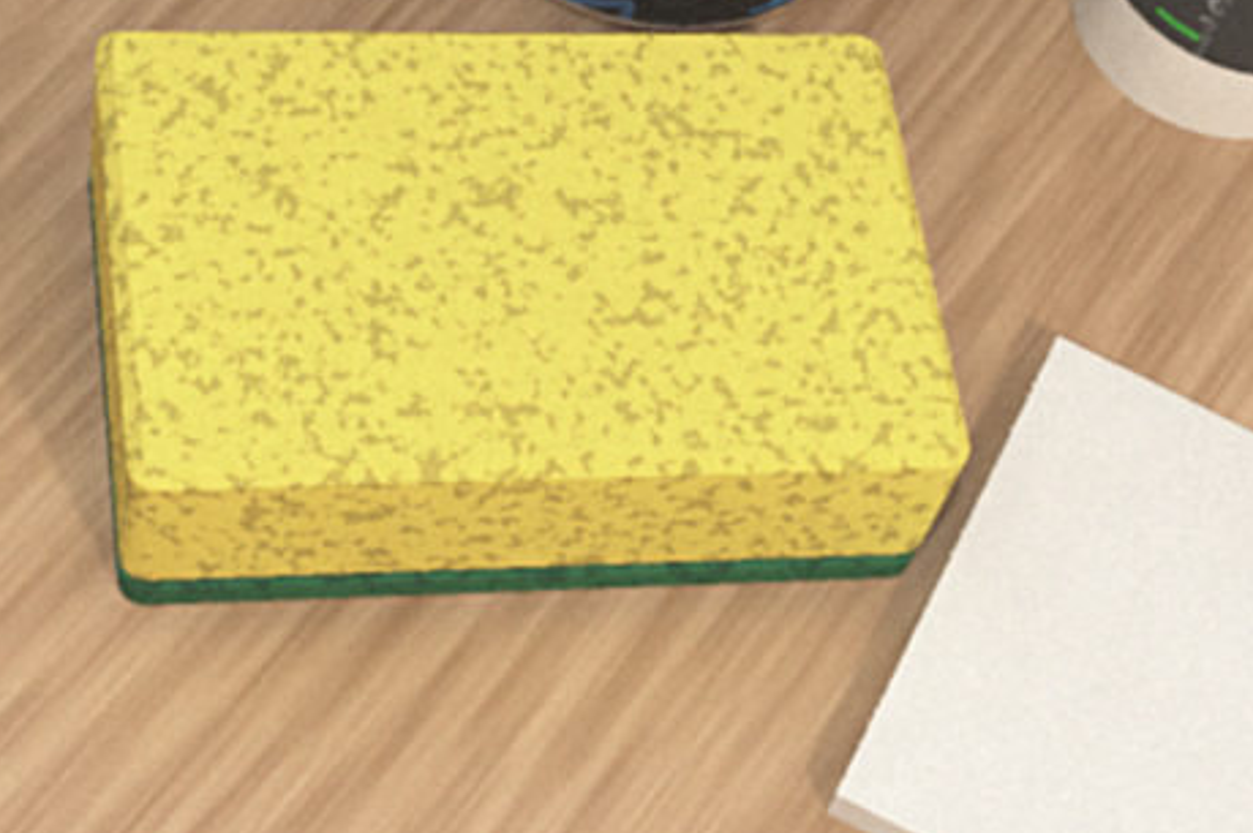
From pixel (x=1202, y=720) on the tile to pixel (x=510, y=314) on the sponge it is 4.2 in.
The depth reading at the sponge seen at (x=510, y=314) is 15.1 in.
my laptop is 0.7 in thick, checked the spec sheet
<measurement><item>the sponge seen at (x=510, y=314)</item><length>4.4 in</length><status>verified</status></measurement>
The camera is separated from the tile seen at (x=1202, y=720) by 16.6 in.
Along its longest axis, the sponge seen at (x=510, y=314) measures 4.4 in.
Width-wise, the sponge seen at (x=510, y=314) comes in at 3 in.
